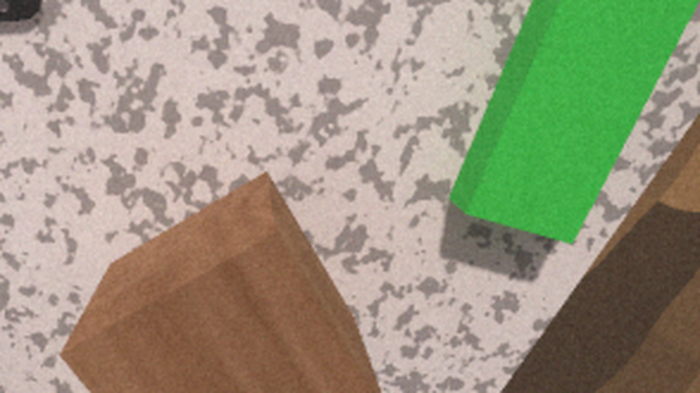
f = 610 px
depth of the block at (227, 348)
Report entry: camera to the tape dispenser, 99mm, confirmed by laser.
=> about 133mm
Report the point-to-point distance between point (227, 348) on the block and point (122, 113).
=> about 78mm
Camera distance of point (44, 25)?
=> about 161mm
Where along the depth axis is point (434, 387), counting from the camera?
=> about 211mm
